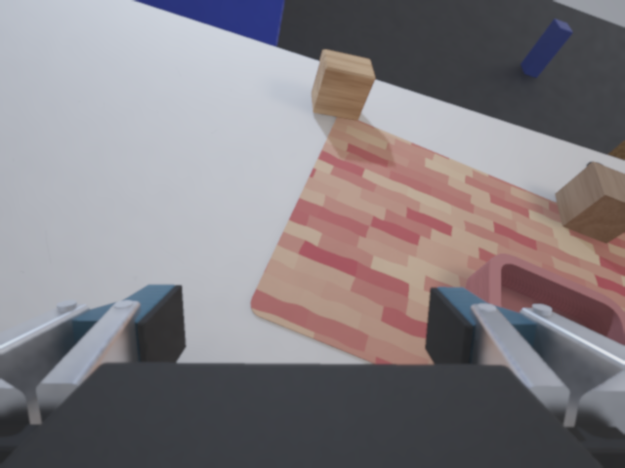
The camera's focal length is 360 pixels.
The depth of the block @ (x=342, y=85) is 28.4 cm.
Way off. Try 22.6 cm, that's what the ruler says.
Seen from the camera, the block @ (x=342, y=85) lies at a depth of 22.6 cm.
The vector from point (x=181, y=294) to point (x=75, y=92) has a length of 17.1 cm.
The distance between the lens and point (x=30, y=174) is 16.5 cm.
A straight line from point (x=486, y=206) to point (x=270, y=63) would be 18.1 cm long.
